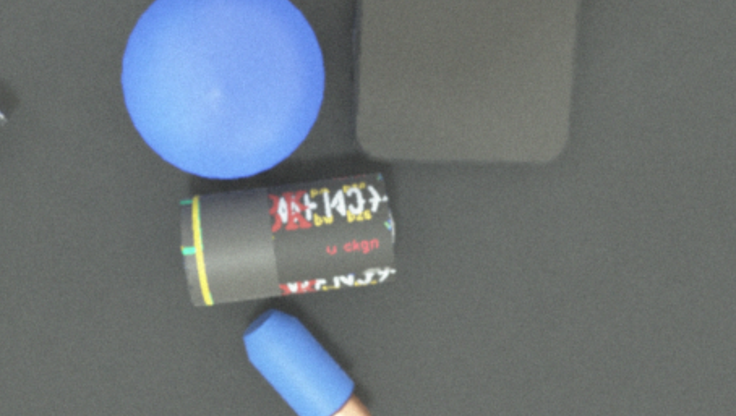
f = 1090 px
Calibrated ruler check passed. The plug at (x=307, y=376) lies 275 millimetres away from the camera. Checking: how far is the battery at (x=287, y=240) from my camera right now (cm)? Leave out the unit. 25.7
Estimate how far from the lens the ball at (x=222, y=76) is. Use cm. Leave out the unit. 23
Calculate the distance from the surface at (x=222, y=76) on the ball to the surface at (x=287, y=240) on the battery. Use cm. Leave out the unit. 4.7
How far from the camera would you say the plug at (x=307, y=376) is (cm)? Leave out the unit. 27.5
